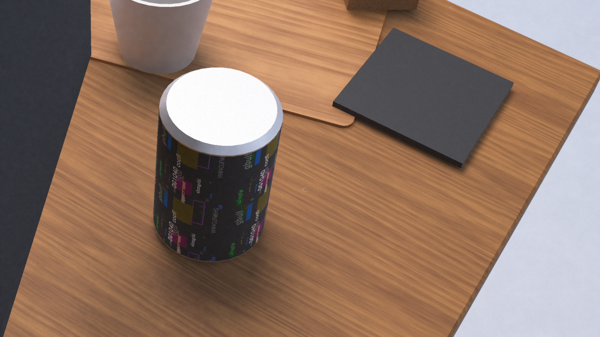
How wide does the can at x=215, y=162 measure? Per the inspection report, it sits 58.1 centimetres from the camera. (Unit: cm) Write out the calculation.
Depth ~ 58.1 cm (as stated)
Edge pixels: (156, 161), (274, 168)
Span in pixels = sqrt((274 - 156)**2 + (168 - 161)**2) = 118 px
Focal length ~ 1040 px
Actual span = depth * span in pixels / focal length = 58.1 * 118 / 1040 = 6.6 cm
